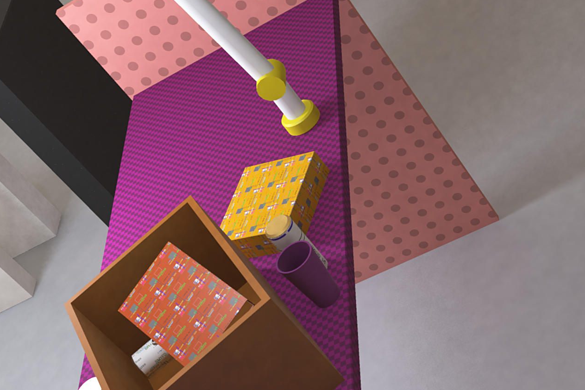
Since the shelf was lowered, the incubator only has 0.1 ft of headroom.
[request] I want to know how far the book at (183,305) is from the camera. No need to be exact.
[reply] Approx. 6 ft.
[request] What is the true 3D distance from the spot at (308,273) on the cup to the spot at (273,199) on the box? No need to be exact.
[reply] Approx. 1 ft.
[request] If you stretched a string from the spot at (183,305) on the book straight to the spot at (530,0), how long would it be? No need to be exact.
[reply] Approx. 8 ft.
